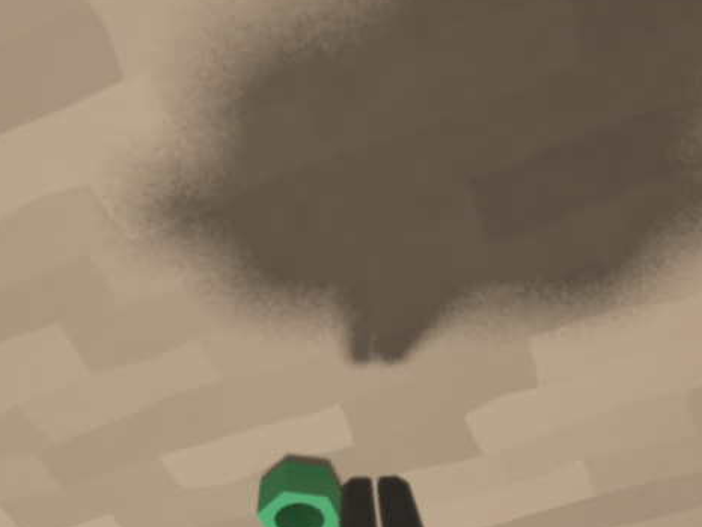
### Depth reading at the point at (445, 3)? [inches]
4.7 in.

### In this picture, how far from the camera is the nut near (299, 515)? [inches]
7.1 in.

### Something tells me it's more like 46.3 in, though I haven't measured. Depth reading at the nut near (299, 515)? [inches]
7.1 in.

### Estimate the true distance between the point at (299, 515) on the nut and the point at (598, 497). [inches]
3.2 in.

